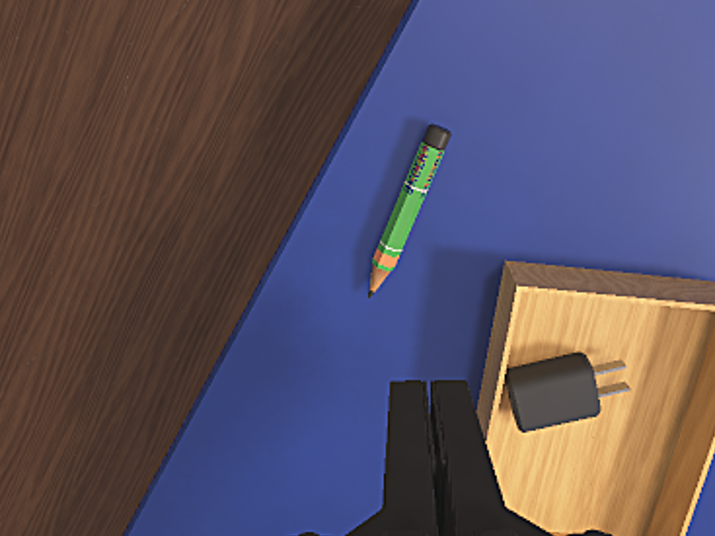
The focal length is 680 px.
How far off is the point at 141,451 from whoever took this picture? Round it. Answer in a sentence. That's 125cm.
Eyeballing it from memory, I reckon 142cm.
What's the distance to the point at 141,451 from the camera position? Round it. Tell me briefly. Depth: 125cm.
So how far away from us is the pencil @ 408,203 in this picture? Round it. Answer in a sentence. That's 30cm.
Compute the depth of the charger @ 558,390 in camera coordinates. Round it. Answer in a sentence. I'd say 32cm.
